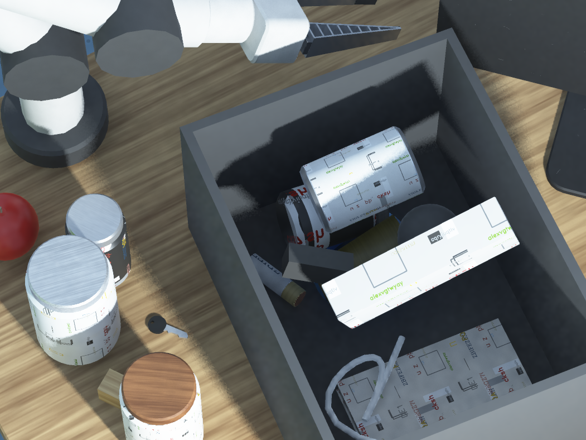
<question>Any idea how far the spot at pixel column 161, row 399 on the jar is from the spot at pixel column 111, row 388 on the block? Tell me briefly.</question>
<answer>That's roughly 13 centimetres.</answer>
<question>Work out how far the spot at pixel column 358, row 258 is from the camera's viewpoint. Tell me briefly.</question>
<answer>Roughly 244 centimetres.</answer>
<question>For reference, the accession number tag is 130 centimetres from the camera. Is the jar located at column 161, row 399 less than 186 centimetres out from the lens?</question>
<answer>Nope</answer>
